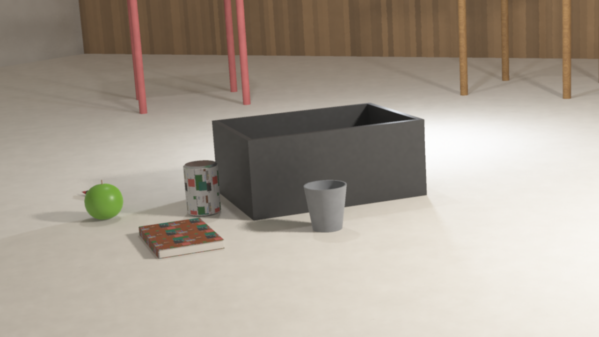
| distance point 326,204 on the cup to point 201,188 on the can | 0.32 meters |
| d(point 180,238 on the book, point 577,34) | 2.99 meters |
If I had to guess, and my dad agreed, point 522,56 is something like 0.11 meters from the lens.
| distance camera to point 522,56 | 4.59 meters |
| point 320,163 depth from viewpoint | 2.11 meters |
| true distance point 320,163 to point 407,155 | 0.2 meters |
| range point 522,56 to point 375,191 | 2.64 meters |
